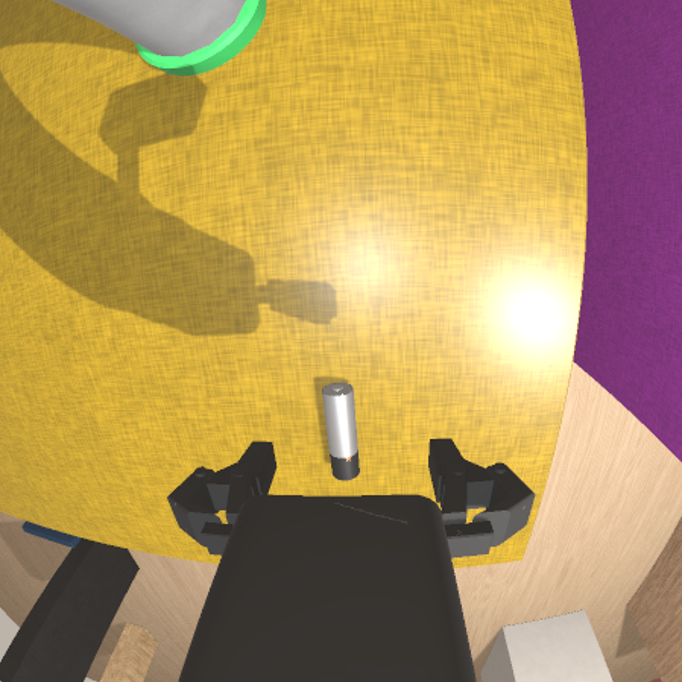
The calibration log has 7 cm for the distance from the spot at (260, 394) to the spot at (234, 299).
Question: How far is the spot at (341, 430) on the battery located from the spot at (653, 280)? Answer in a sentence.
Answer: The direct distance between the spot at (341, 430) on the battery and the spot at (653, 280) works out to 61 cm.

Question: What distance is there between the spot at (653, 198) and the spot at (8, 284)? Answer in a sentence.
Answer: Taking depth into account, the spot at (653, 198) and the spot at (8, 284) are 88 cm apart.

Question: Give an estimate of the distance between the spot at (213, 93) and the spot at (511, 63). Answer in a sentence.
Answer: From the spot at (213, 93) to the spot at (511, 63) it is 19 cm.

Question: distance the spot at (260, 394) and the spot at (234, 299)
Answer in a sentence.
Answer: The spot at (260, 394) and the spot at (234, 299) are 7 cm apart.

